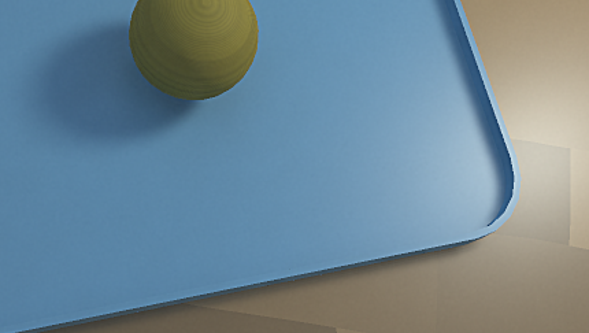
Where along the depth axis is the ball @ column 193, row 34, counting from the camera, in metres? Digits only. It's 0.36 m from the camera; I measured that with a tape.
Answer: 0.36
